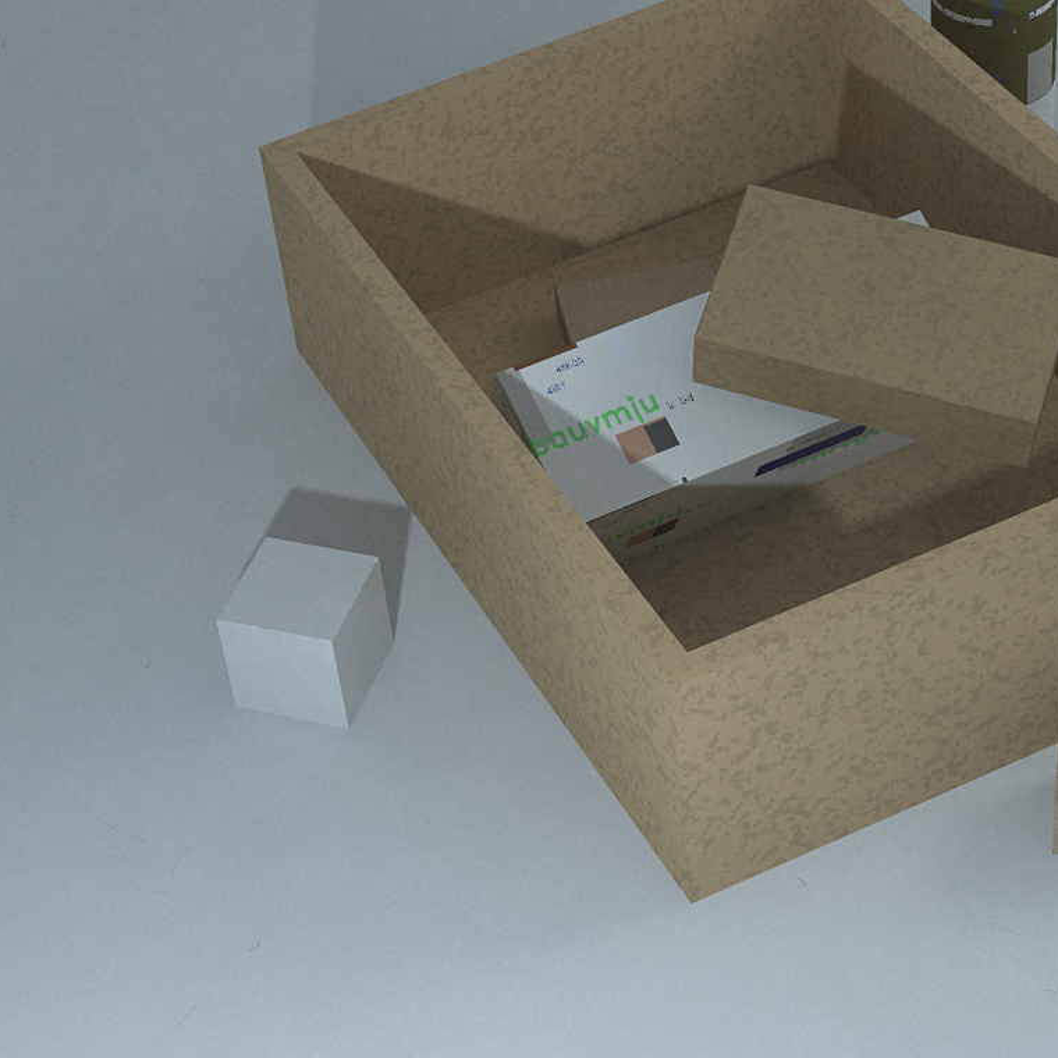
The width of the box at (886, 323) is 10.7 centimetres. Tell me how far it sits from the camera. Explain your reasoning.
True size ≈ 10.7 cm, as given
Edges: (857, 424), (908, 223)
Size in pixels = √((908 − 857)² + (424 − 223)²) = 207 px
Focal length ≈ 2910 px
Depth = focal length × true size / size in pixels = 2910 × 10.7 / 207 = 150.4 cm
